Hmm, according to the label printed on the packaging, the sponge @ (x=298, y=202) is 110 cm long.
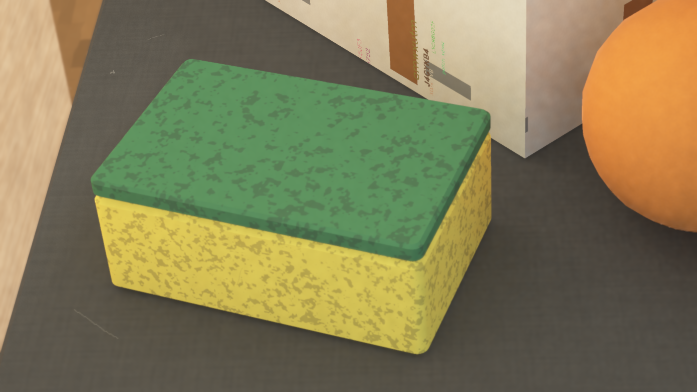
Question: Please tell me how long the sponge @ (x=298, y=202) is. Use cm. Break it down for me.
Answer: 110 cm can't be right, so I'll go by the picture.
Depth ≈ 44.7 cm
Opposite edges: (109, 154), (480, 238)
Apparent span = √((480 - 109)² + (238 - 154)²) = 380 px
Focal length ≈ 1580 px
Real span = depth × apparent span / focal length = 44.7 × 380 / 1580 = 10.8 cm
